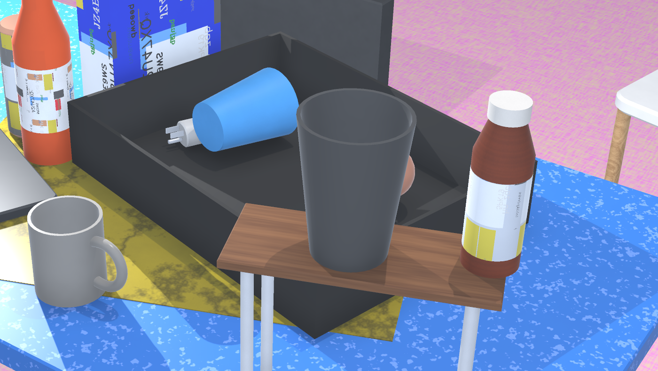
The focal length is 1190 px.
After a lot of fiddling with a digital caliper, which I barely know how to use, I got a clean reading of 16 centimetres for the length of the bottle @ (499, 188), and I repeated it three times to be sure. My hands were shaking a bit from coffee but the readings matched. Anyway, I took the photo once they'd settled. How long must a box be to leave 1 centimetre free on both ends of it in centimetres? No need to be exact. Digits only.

18

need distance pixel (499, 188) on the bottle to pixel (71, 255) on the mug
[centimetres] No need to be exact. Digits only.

49

